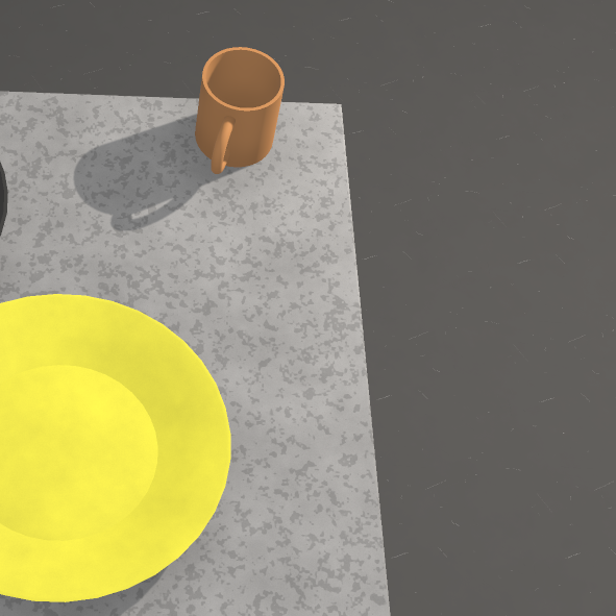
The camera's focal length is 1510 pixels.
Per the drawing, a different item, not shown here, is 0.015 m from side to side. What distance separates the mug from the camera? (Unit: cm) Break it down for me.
Actual span ≈ 10.3 cm
Edge pixels: (231, 166), (247, 48)
Apparent span = sqrt((247 - 231)^2 + (166 - 48)^2) = 119 px
Distance from the camera = focal length * actual span / apparent span = 1510 * 10.3 / 119 = 130.7 cm
